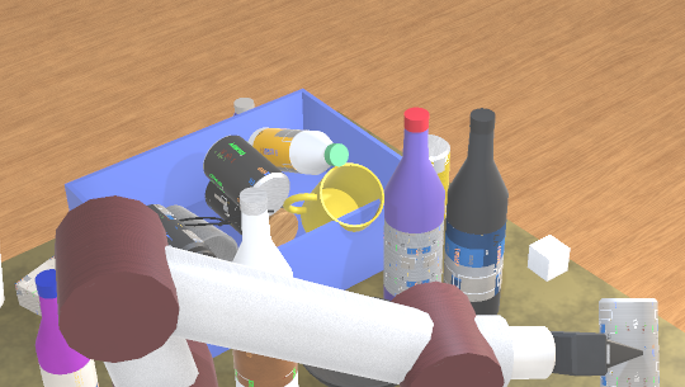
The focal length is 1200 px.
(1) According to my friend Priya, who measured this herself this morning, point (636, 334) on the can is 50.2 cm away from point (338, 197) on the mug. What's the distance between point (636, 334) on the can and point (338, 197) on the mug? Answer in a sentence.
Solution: I get 50.2 cm.
